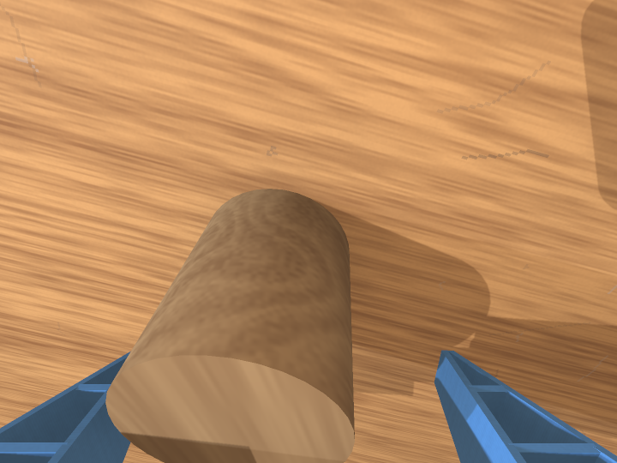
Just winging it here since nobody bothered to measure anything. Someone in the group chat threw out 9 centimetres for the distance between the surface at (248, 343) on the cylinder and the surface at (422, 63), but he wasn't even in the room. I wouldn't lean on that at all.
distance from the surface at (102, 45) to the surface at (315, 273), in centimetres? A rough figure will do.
I get 7 centimetres.
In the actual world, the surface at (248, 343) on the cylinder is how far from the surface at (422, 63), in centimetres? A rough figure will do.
About 7 centimetres apart.
